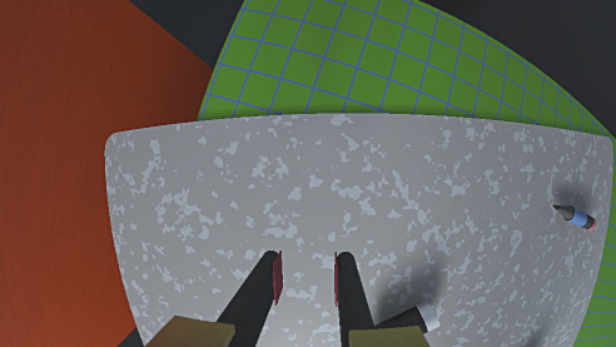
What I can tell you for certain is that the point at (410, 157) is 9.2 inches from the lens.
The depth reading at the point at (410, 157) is 9.2 inches.
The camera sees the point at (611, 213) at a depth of 8.9 inches.
